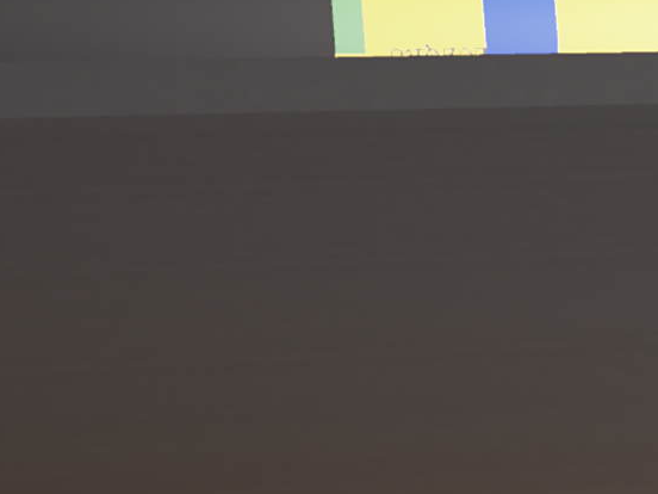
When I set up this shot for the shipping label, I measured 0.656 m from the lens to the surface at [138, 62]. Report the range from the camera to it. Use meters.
0.656
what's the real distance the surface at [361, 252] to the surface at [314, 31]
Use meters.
0.053
